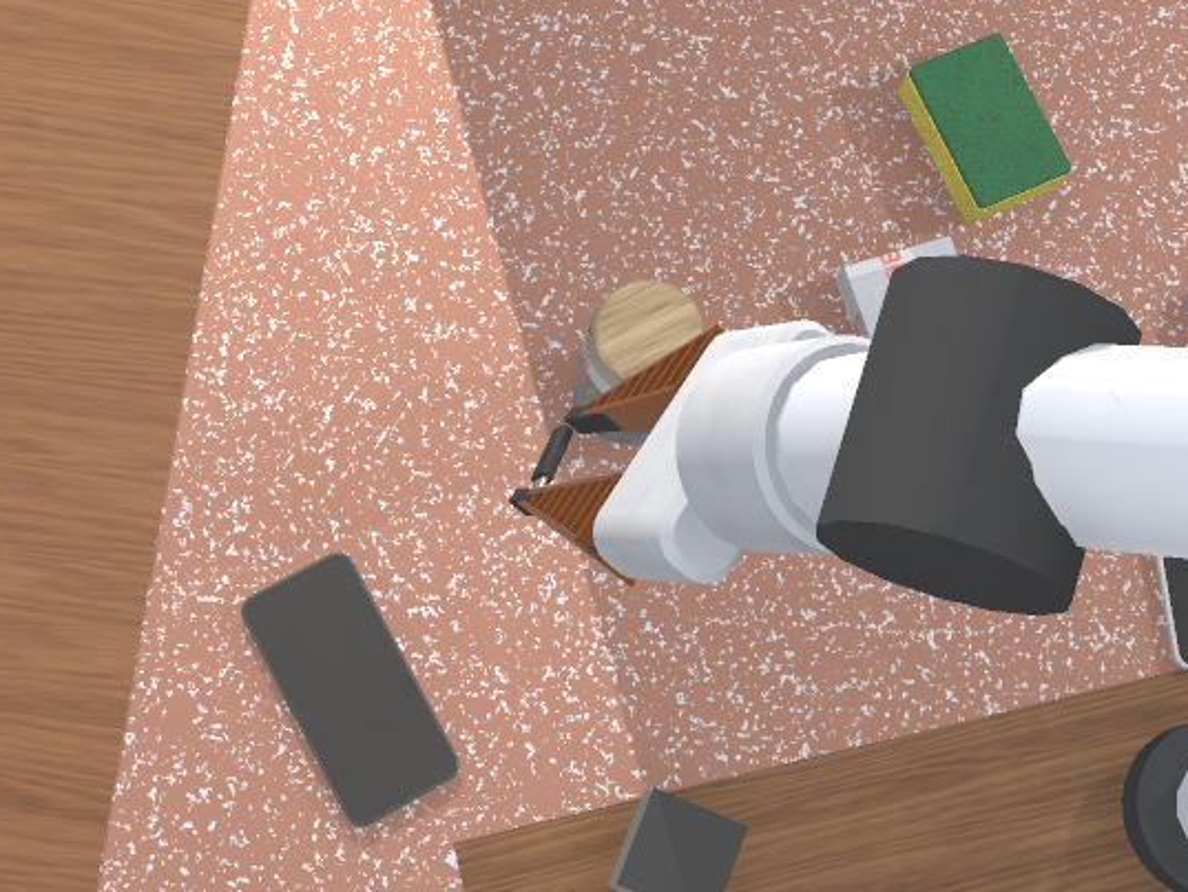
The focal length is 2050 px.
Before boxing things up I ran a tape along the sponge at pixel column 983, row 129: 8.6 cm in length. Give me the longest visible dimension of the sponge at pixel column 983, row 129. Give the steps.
Real size = 8.6 cm (from the question)
Answer: 8.6 cm
